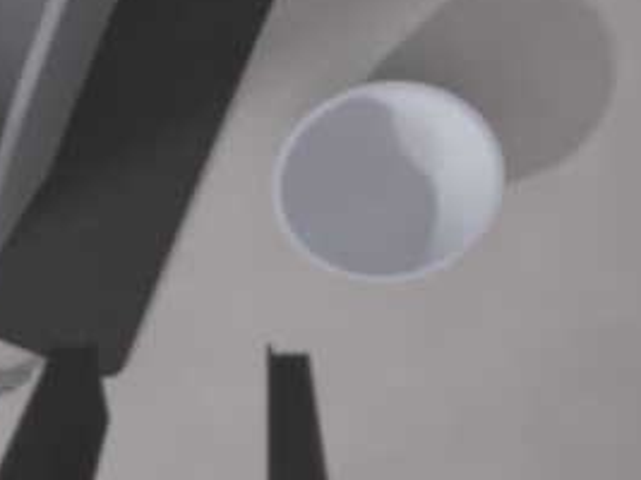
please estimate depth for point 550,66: 0.243 metres.
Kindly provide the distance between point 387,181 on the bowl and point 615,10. 0.109 metres.
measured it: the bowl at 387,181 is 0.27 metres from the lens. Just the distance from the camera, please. 0.27 metres.
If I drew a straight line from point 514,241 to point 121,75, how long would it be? 0.178 metres.
